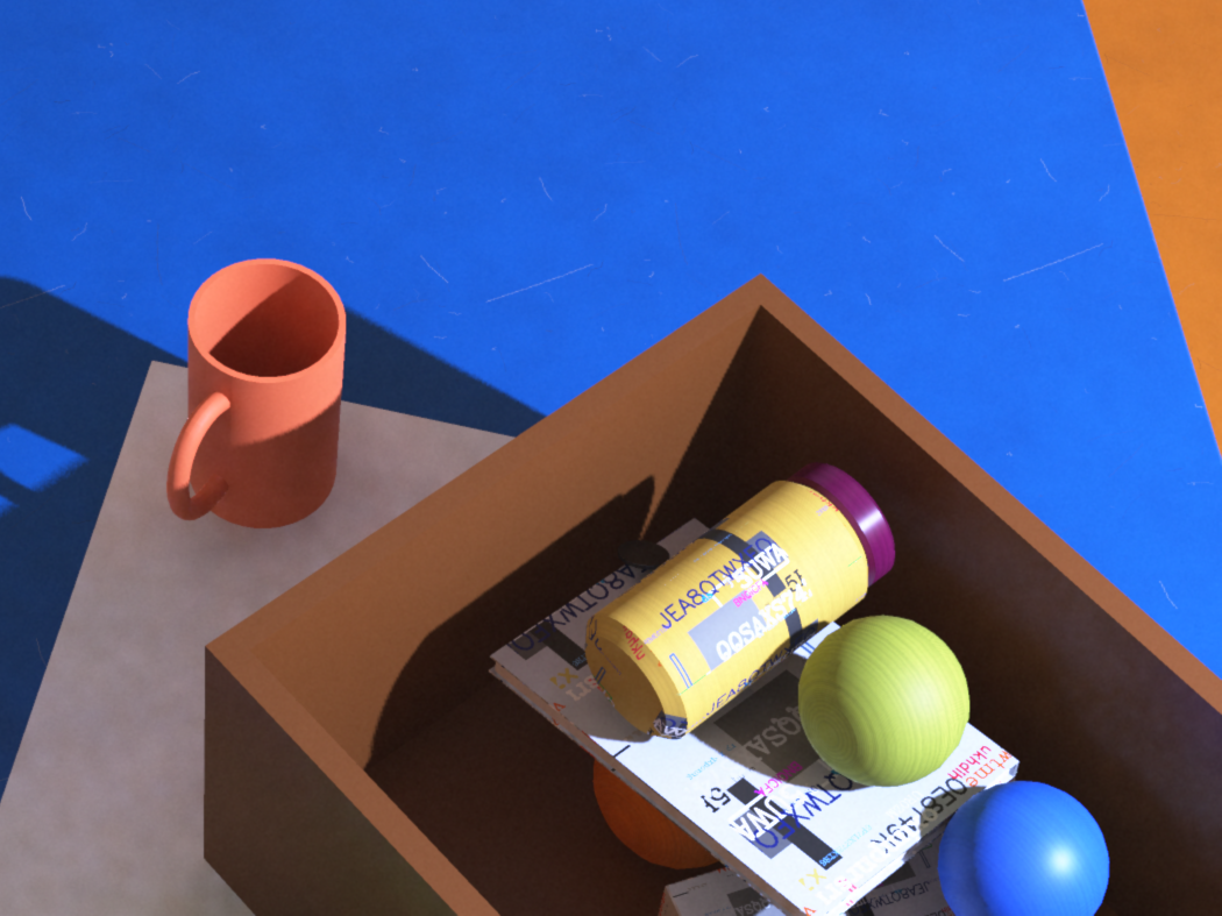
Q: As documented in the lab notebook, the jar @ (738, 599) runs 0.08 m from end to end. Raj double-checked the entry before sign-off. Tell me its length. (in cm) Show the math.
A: Physical size = 8.0 cm (your figure)
There's nothing to calculate: the length is 8.0 cm.
